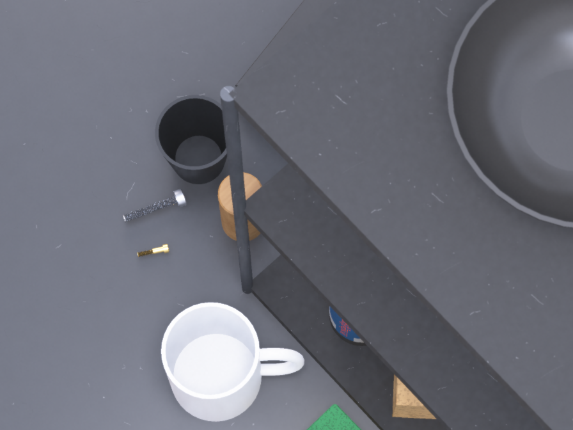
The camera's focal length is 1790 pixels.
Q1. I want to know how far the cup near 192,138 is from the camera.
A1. 160.6 centimeters

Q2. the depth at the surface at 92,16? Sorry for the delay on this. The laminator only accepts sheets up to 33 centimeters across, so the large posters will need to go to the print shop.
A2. 164.3 centimeters

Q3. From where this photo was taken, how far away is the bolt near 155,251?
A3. 157.5 centimeters

